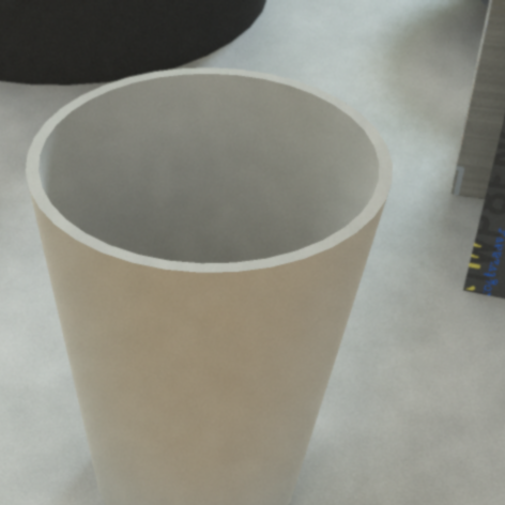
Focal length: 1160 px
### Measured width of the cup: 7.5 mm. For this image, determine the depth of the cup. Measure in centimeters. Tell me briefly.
25.7 centimeters, roughly.

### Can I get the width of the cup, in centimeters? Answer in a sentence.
I think there's been a mix-up: it looks like 7.5 centimeters, not 7.5 mm.

